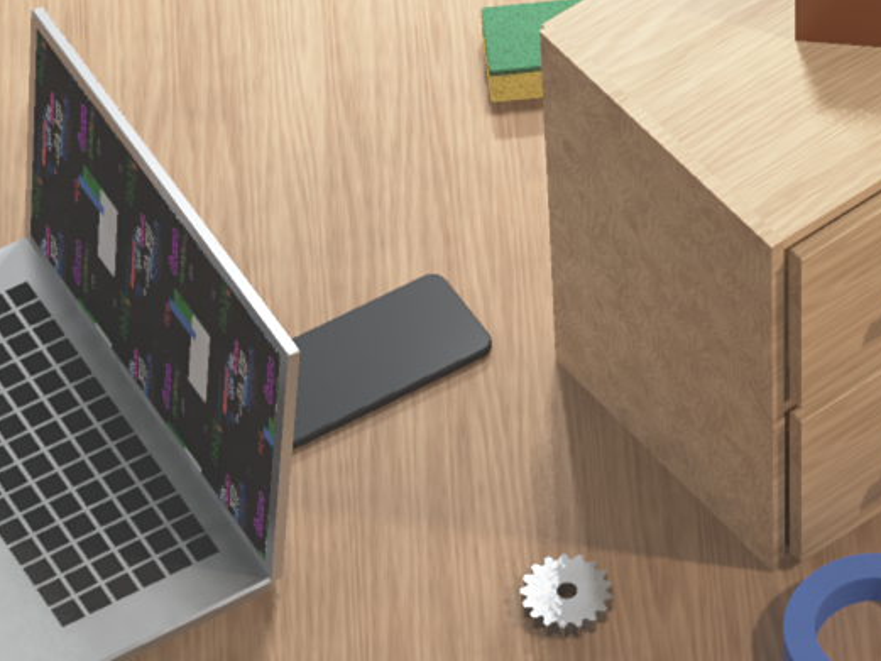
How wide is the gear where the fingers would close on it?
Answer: 0.06 meters
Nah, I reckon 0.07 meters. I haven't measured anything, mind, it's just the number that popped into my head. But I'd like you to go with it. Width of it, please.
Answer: 0.06 meters
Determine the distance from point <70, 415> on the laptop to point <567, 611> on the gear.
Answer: 0.36 meters
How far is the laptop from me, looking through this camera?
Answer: 3.76 meters
